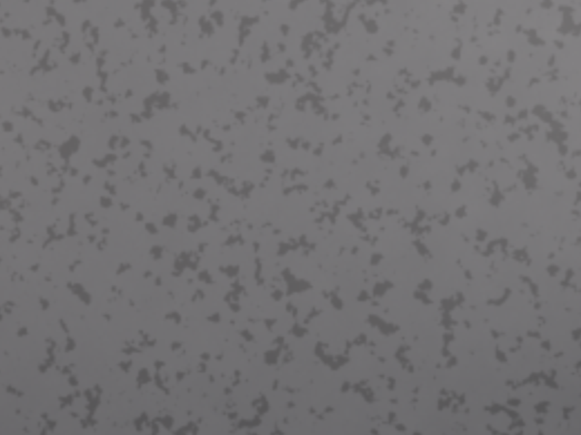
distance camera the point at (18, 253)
12 cm
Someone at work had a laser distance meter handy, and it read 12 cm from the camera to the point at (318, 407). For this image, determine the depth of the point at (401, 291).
12 cm
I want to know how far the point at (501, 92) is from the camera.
12 cm
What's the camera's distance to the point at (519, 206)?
12 cm
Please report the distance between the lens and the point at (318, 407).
12 cm
